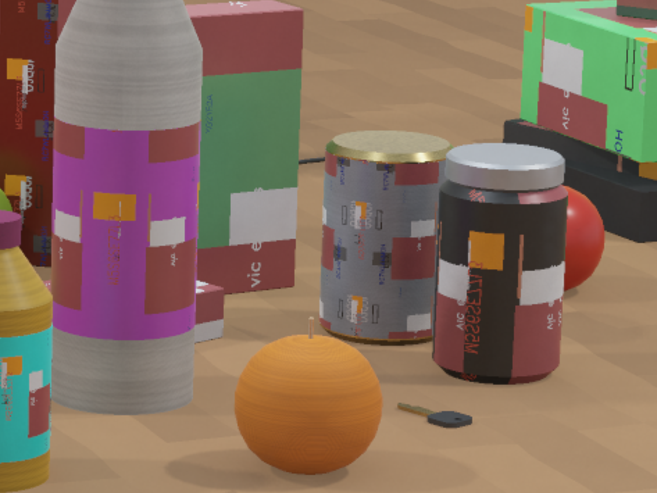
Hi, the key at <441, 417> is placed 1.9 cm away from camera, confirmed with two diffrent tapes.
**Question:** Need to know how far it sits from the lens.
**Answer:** That 1.9 cm doesn't fit this picture. I'd estimate 1.9 meters.

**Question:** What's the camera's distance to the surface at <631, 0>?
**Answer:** 2.4 meters

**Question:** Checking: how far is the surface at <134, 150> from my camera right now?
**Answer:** 1.86 meters

